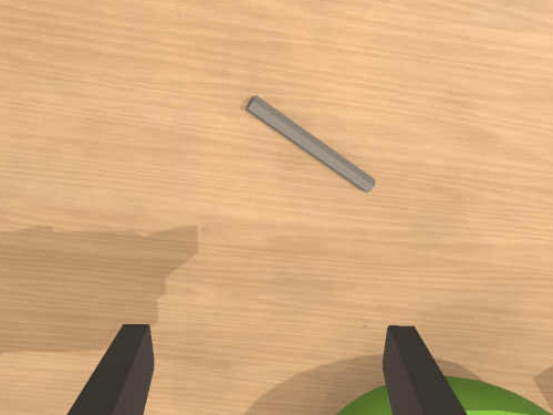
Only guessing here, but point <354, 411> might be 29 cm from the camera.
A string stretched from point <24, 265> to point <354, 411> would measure 16.2 cm.
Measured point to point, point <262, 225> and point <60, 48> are 10.4 cm apart.
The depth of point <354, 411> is 23 cm.
